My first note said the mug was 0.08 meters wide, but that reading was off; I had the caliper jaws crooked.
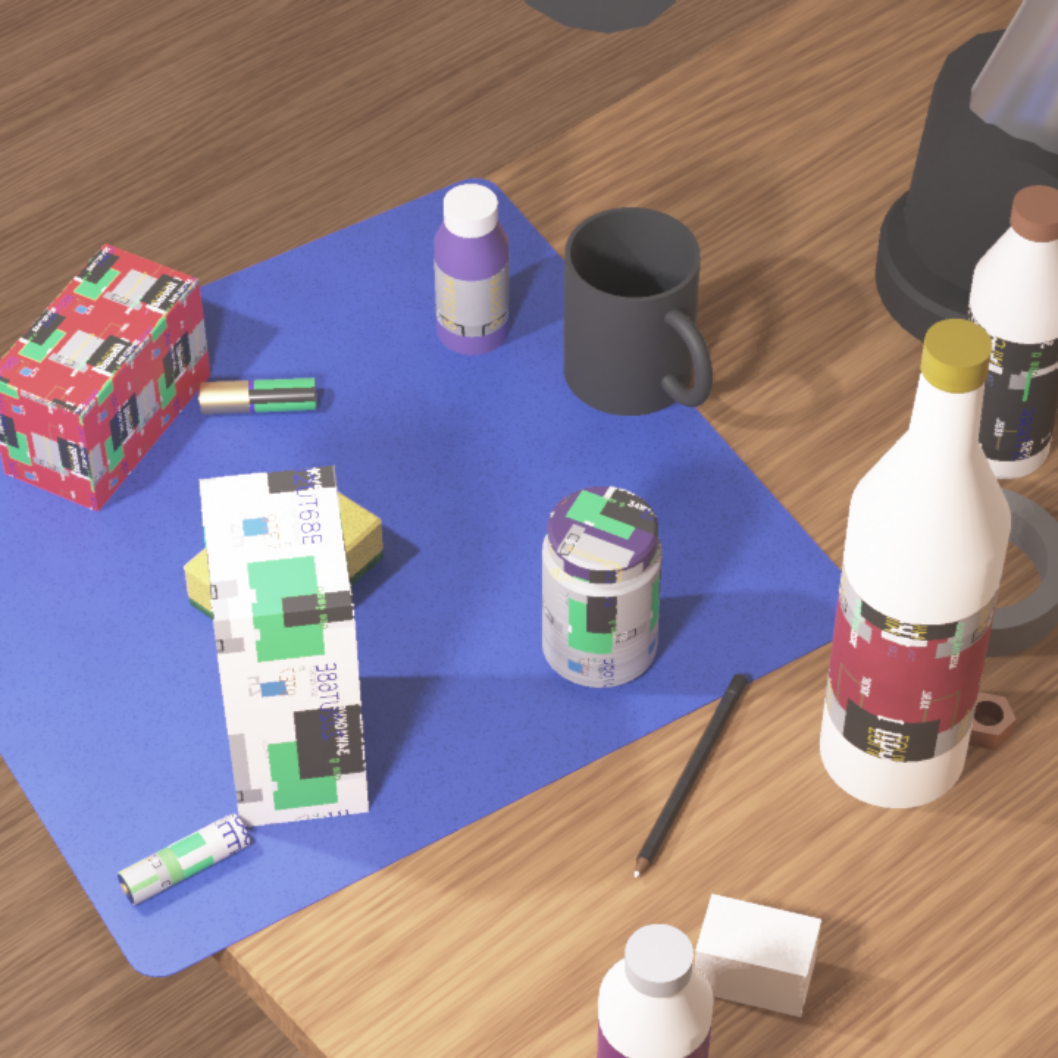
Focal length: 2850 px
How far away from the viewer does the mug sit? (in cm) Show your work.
True size ≈ 7.3 cm
Opposite edges: (565, 311), (695, 311)
Apparent size = 695 - 565 = 130 px
Distance from the camera = focal length · true size / apparent size = 2850 · 7.3 / 130 = 160.0 cm
